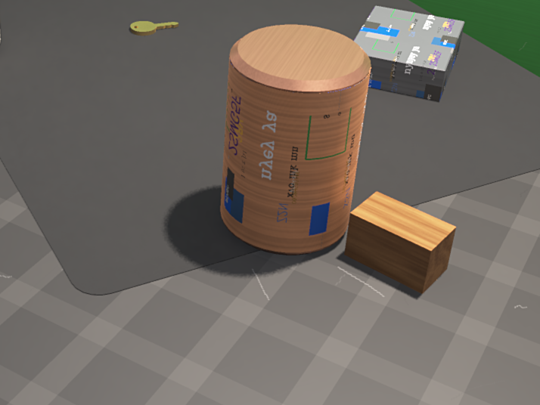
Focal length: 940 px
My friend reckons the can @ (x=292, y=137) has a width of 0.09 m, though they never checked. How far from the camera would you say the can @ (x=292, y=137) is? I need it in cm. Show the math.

Physical span ≈ 7.2 cm
Endpoints: (224, 134), (359, 145)
Span in pixels = √((359 − 224)² + (145 − 134)²) = 135 px
Distance from the camera = focal length × physical span ÷ span in pixels = 940 × 7.2 ÷ 135 = 50.1 cm
